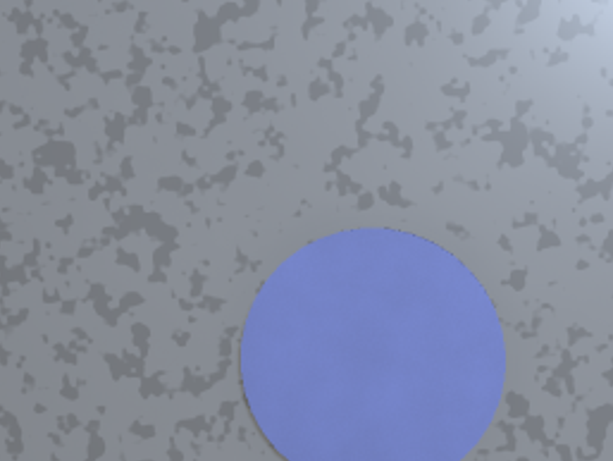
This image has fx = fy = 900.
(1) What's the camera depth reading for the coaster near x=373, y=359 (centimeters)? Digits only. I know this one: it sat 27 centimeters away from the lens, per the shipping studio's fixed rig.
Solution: 27
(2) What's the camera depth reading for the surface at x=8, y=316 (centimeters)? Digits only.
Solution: 29.3
